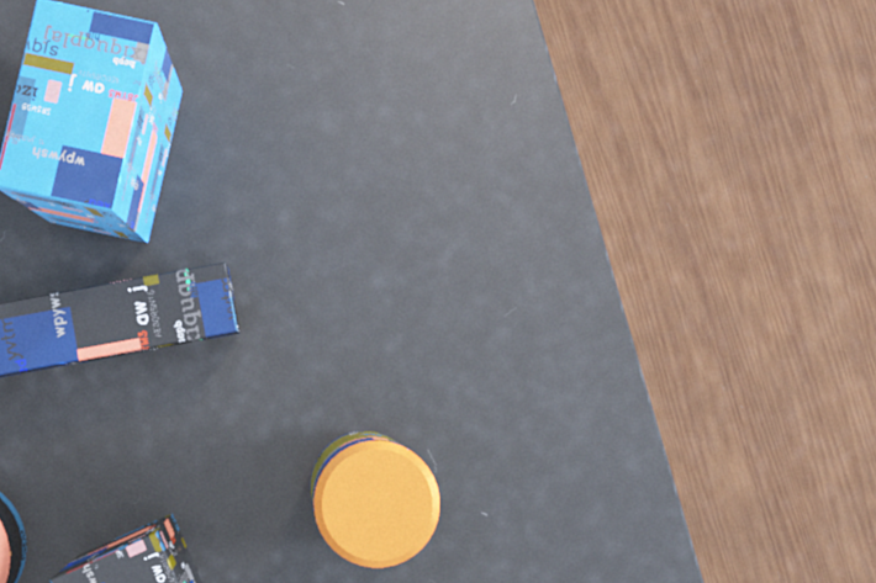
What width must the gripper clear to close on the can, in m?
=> 0.066 metres
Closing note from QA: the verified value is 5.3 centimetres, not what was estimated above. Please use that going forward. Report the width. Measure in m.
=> 0.053 metres
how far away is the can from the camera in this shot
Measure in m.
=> 0.521 metres
